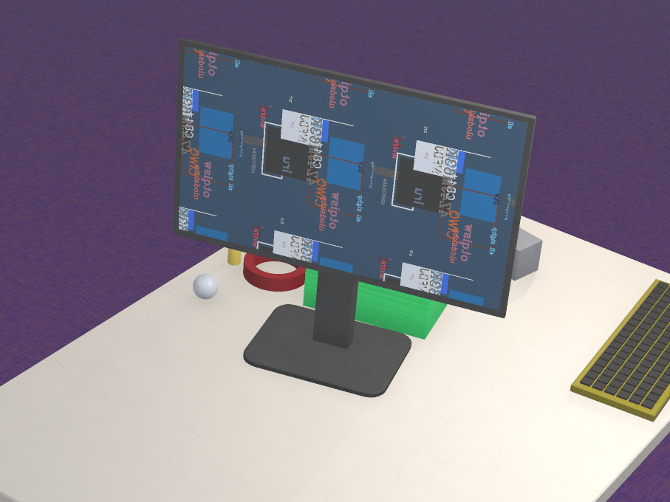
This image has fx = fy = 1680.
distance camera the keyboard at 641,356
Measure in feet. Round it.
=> 8
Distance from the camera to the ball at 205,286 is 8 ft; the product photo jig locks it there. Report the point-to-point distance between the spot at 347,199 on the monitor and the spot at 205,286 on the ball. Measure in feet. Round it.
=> 1
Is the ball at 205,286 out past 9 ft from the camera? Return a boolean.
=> False
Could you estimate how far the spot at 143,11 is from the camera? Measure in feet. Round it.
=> 17
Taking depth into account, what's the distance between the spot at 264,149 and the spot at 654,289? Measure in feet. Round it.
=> 2
